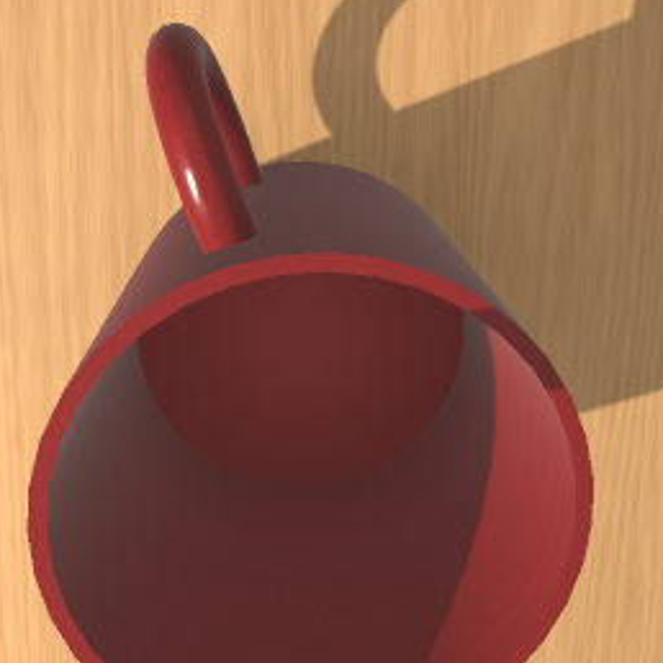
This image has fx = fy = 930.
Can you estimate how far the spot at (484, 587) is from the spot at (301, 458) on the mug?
approximately 3.3 in
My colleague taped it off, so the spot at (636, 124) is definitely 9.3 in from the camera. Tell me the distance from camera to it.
9.3 in
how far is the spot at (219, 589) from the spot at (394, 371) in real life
approximately 3 in
